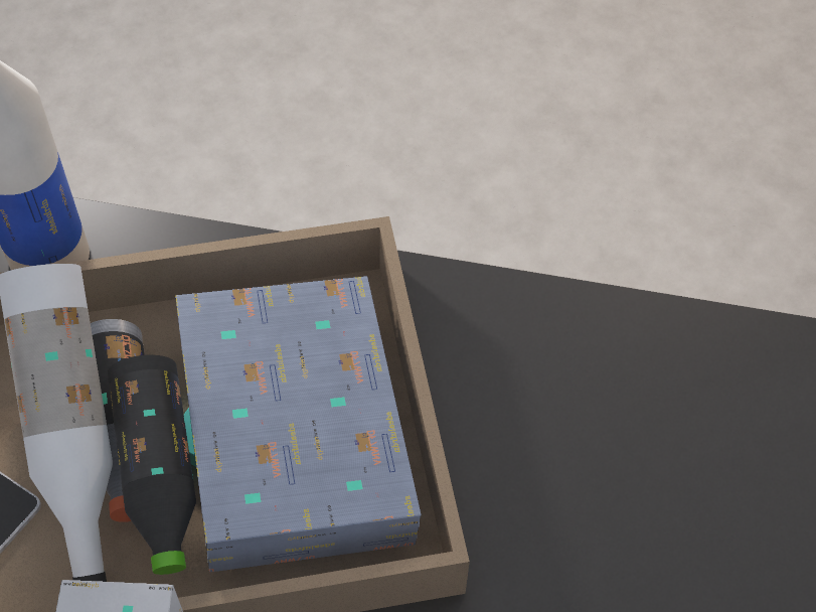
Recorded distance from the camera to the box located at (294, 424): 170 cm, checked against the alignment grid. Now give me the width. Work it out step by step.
Depth = 170.0 cm, as given
Endpoints: (193, 433), (396, 408)
Size in pixels = sqrt((396 - 193)^2 + (433 - 408)^2) = 205 px
Focal length: about 1300 px
Real size = depth * size in pixels / focal length = 170.0 * 205 / 1300 = 26.8 cm
